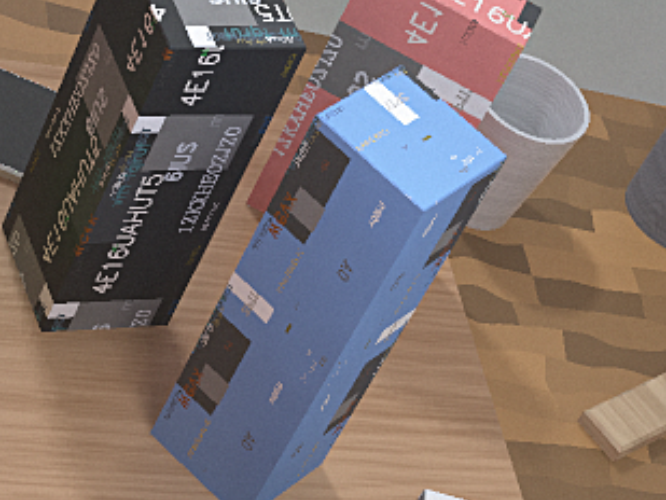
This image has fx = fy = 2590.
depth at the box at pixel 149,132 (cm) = 120
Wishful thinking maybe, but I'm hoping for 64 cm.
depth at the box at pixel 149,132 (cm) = 120
